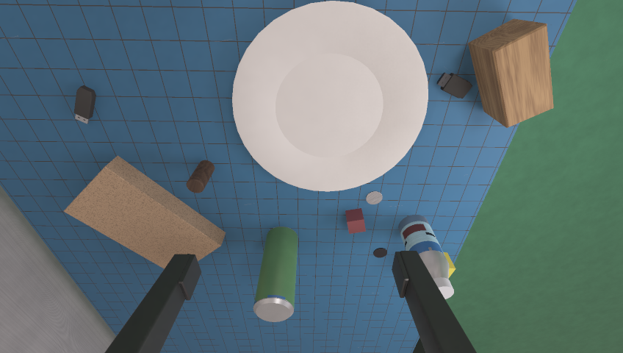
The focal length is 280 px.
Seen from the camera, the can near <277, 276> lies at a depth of 37 centimetres.
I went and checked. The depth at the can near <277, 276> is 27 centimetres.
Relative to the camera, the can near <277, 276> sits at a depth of 27 centimetres.
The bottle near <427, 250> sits 28 centimetres from the camera.
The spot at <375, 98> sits 24 centimetres from the camera.
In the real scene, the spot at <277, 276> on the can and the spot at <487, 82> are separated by 25 centimetres, point to point.
